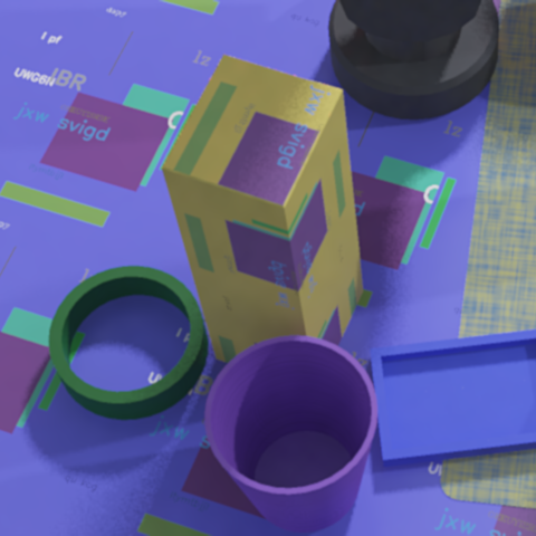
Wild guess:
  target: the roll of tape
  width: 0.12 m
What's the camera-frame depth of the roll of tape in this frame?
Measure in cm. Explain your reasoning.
Physical size ≈ 9.0 cm
Edge pixels: (55, 367), (202, 318)
Size in pixels = √((202 - 55)² + (367 - 318)²) = 155 px
Focal length ≈ 1640 px
Depth = focal length · physical size / size in pixels = 1640 · 9.0 / 155 = 95.2 cm
